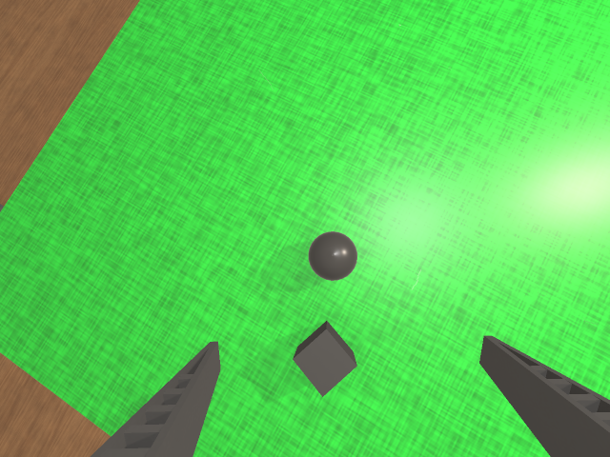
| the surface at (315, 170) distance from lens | 255 millimeters |
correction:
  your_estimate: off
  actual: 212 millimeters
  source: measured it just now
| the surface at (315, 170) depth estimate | 212 millimeters |
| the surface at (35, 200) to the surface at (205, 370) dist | 262 millimeters |
